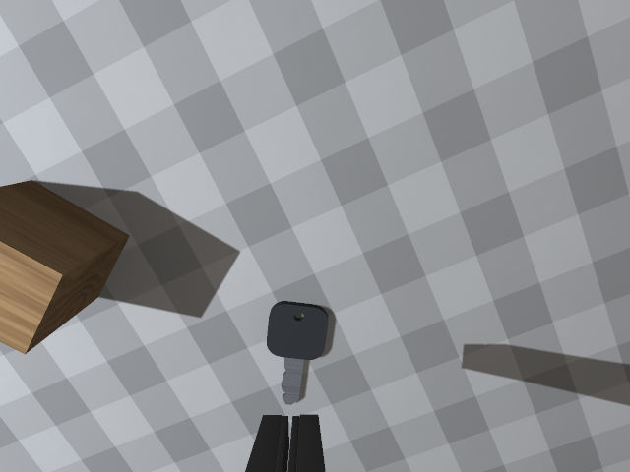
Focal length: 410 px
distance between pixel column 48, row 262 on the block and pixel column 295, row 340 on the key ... 4in
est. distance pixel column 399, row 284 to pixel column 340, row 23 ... 4in
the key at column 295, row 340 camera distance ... 7in
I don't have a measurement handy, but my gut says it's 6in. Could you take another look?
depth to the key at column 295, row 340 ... 7in
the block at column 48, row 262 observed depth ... 5in
